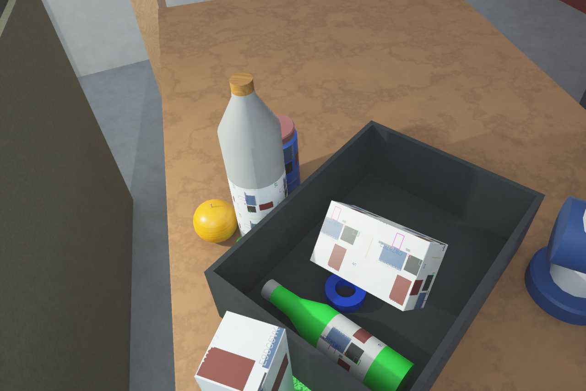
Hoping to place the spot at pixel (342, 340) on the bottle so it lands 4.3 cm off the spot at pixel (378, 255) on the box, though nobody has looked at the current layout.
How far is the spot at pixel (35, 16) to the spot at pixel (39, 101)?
About 27.8 cm apart.
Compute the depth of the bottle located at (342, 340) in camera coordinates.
Roughly 60.6 cm from the viewpoint.
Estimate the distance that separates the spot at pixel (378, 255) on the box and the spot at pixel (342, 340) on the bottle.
About 12.2 cm, straight-line.
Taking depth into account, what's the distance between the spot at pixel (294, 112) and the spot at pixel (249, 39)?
Around 36.2 cm.
